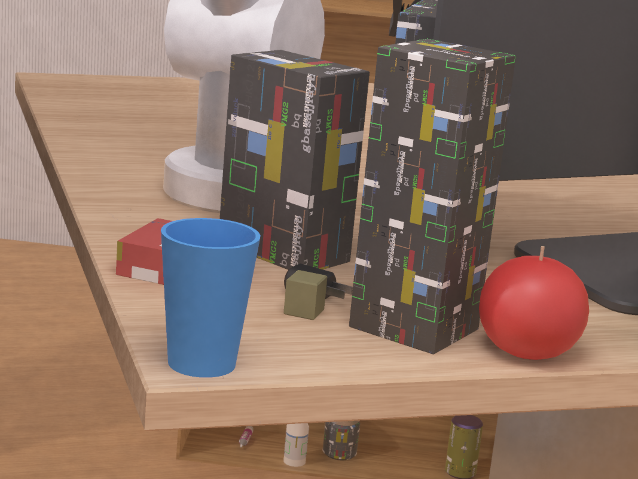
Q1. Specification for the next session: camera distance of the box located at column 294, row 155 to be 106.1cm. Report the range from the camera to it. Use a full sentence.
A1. Seen from the camera, the box located at column 294, row 155 lies at a depth of 106.5cm.

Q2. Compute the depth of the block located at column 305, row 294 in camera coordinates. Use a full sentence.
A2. The distance from the camera to the block located at column 305, row 294 is 98.3cm.

